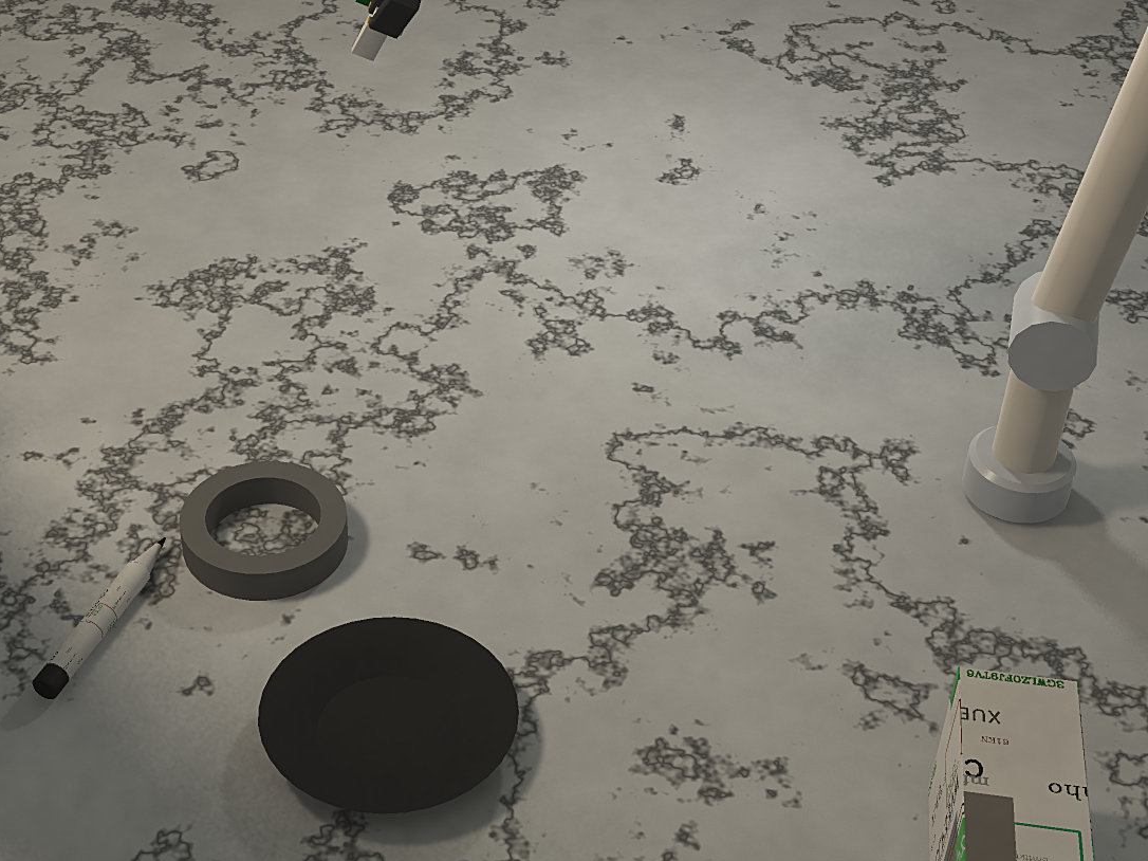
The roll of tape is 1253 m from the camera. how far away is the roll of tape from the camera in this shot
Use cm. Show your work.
1253 m can't be right, so I'll go by the picture.
Actual size ≈ 10.8 cm
Edge pixels: (180, 538), (347, 523)
Size in the image = √((347 − 180)² + (538 − 523)²) = 168 px
Focal length ≈ 1920 px
Distance from the camera = focal length × actual size / size in the image = 1920 × 10.8 / 168 = 123.4 cm
